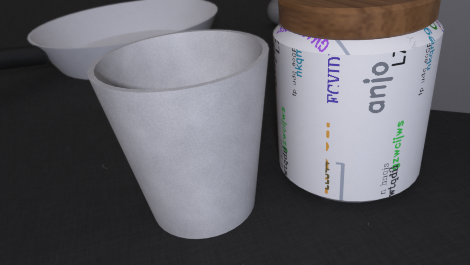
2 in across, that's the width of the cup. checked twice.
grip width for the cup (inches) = 2
